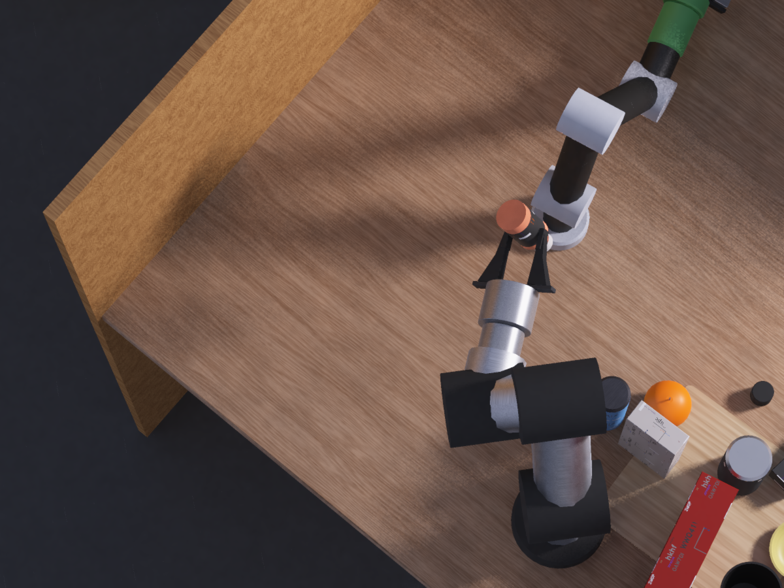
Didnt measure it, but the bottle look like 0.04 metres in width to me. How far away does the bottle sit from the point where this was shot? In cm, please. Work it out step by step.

Real span ≈ 4.4 cm
Endpoints: (511, 236), (532, 212)
Span in pixels = sqrt((532 - 511)^2 + (236 - 212)^2) = 32 px
Focal length ≈ 2950 px
Depth = focal length * real span / span in pixels = 2950 * 4.4 / 32 = 405.6 cm
